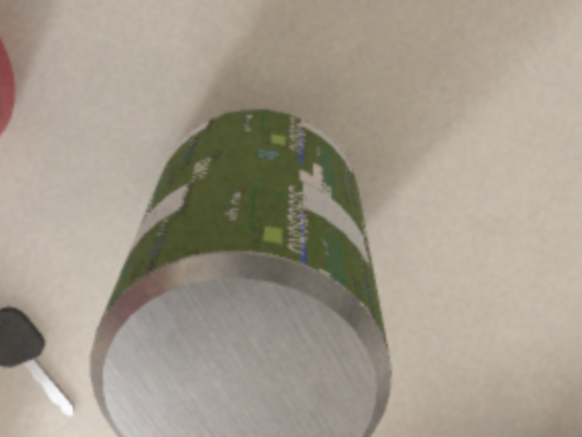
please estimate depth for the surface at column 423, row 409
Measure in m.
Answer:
0.309m
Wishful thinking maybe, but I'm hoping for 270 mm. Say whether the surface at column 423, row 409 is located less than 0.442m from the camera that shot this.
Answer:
yes
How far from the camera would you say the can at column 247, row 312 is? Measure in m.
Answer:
0.157m
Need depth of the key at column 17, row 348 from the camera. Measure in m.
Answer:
0.292m
